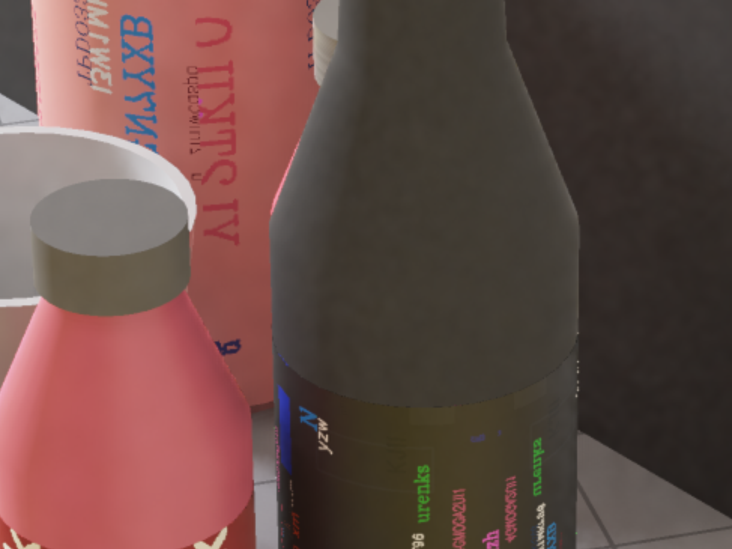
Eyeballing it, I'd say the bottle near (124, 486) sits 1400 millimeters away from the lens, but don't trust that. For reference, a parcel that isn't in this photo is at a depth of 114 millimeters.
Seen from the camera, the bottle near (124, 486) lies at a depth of 817 millimeters.
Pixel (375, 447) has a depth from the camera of 827 millimeters.
